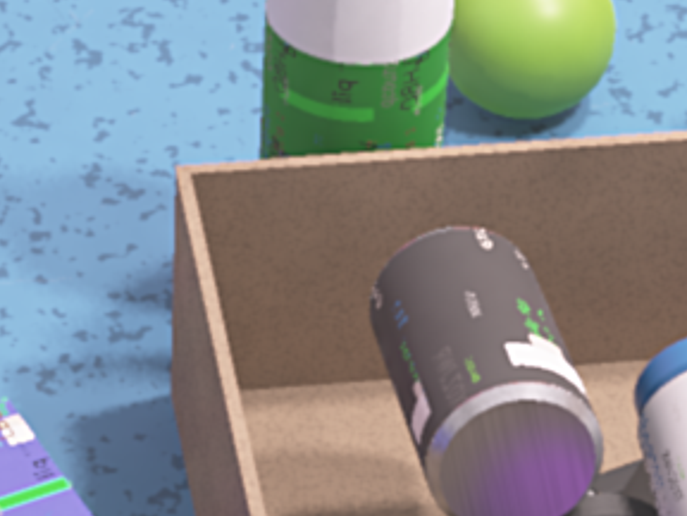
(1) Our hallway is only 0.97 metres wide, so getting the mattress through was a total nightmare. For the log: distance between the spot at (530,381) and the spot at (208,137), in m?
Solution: Around 0.39 metres, point to point.
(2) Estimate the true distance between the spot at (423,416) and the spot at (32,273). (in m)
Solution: They're about 0.31 metres apart.
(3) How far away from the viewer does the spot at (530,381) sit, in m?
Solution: It's 1.32 metres away.
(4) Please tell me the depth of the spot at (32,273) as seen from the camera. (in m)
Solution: Roughly 1.6 metres.
